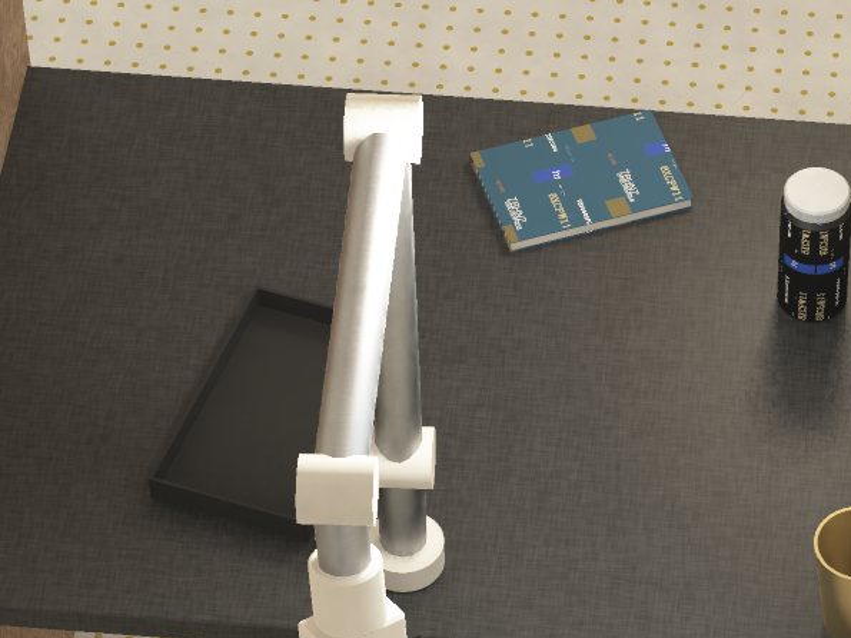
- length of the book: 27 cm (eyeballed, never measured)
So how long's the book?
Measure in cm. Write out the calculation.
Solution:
Depth ≈ 455.4 cm
Endpoints: (488, 202), (672, 158)
Apparent size = √((672 - 488)² + (202 - 158)²) = 189 px
Focal length ≈ 4780 px
Actual size = depth × apparent size / focal length = 455.4 × 189 / 4780 = 18.0 cm
